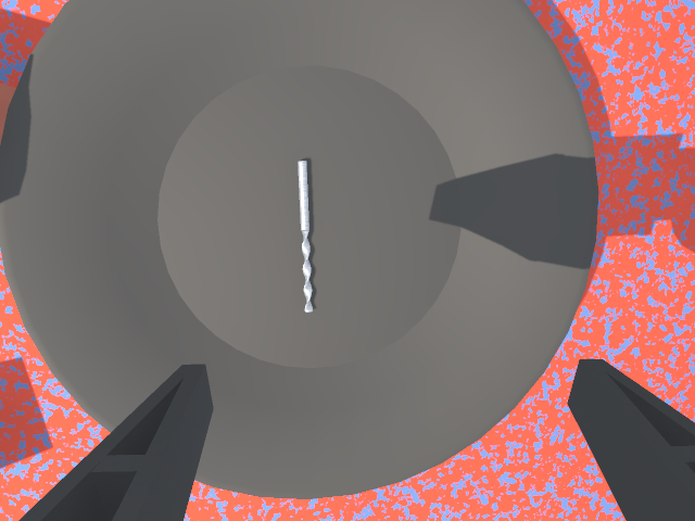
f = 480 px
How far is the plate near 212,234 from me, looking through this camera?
17.8 cm
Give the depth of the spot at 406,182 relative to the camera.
18.2 cm
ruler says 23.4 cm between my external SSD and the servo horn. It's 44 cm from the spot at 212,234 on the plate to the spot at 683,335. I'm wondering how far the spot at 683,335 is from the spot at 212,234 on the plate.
44 cm
